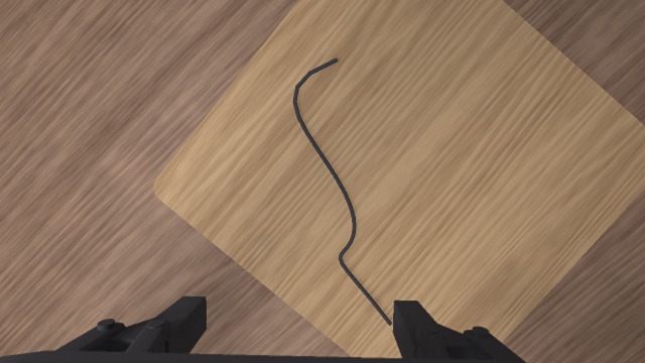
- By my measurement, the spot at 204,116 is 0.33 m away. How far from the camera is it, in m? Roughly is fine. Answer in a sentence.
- The spot at 204,116 has a depth from the camera of 0.33 m.
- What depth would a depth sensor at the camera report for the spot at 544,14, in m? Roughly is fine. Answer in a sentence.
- The camera is separated from the spot at 544,14 by 0.32 m.
